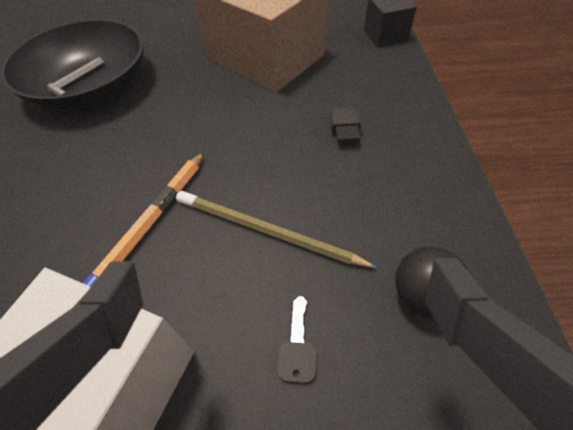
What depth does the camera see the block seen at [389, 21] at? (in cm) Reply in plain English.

The camera sees the block seen at [389, 21] at a depth of 35.5 centimetres.

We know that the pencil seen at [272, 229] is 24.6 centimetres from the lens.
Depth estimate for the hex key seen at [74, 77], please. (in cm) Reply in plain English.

The camera is separated from the hex key seen at [74, 77] by 34.9 centimetres.

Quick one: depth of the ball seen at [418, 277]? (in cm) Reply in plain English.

The camera sees the ball seen at [418, 277] at a depth of 19.4 centimetres.

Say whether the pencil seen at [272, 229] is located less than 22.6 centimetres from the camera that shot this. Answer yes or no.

no

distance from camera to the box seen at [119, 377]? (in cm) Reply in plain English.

The camera sees the box seen at [119, 377] at a depth of 14.8 centimetres.

